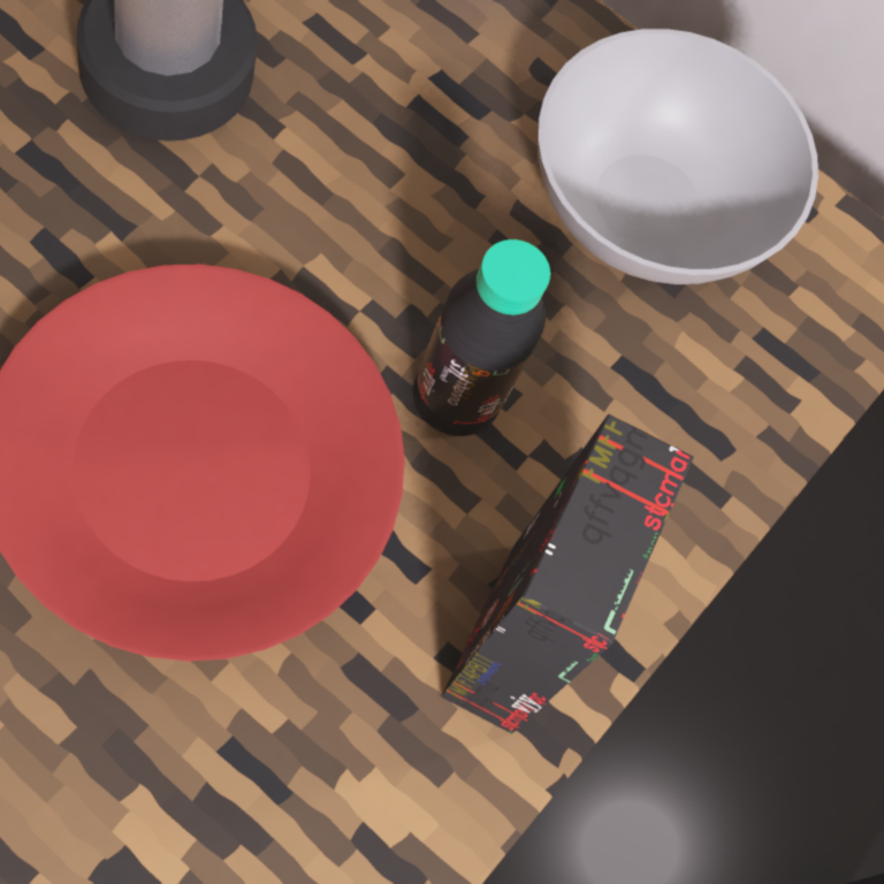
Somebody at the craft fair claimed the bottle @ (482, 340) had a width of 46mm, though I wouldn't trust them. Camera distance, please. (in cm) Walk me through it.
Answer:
Physical span ≈ 4.5 cm
Opposite edges: (440, 315), (527, 359)
Span in the image = √((527 - 440)² + (359 - 315)²) = 97 px
Focal length ≈ 1550 px
Distance from the camera = focal length × physical span / span in the image = 1550 × 4.5 / 97 = 71.9 cm
